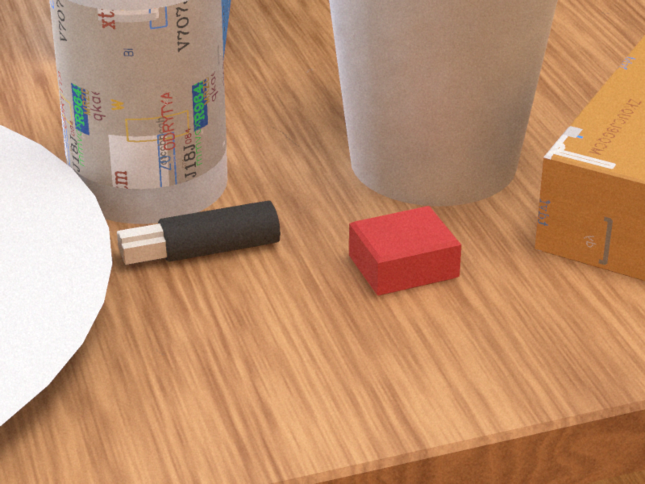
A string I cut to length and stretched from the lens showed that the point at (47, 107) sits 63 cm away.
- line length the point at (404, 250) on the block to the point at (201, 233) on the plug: 7 cm.
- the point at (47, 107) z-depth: 63 cm.
